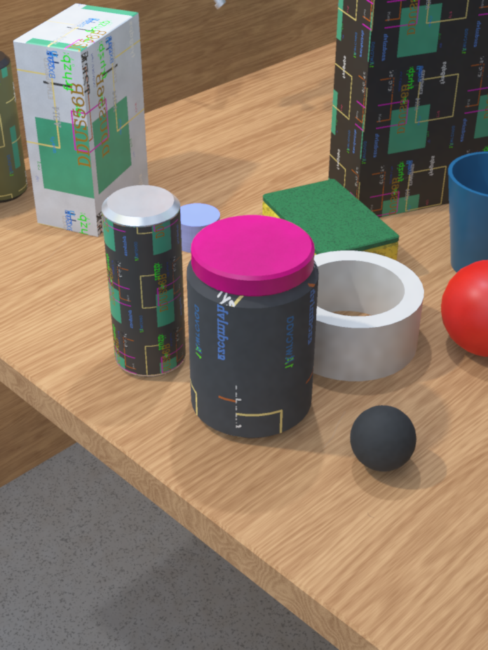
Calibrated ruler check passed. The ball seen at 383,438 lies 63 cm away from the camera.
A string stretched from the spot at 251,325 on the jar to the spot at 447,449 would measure 16.5 cm.
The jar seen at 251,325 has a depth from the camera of 62 cm.
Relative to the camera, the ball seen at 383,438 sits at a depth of 63 cm.
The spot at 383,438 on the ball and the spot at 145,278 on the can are 19.2 cm apart.
